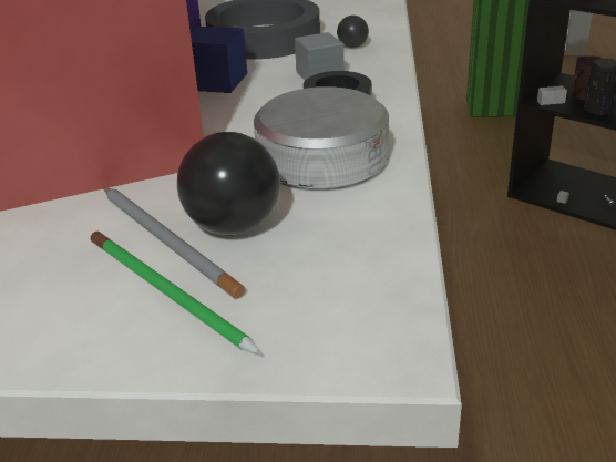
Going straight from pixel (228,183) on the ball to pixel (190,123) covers 10.2 cm.
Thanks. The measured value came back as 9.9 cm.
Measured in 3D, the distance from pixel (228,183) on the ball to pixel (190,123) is 9.9 cm.
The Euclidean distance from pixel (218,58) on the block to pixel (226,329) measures 28.5 cm.
